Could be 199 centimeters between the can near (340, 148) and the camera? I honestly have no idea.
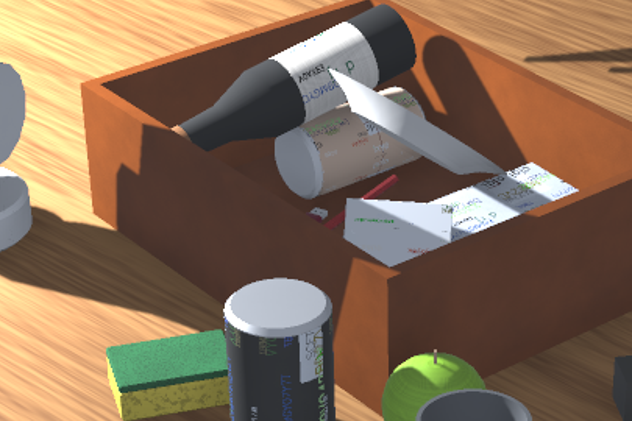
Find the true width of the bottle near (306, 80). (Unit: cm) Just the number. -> 6
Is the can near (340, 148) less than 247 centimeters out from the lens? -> Yes.
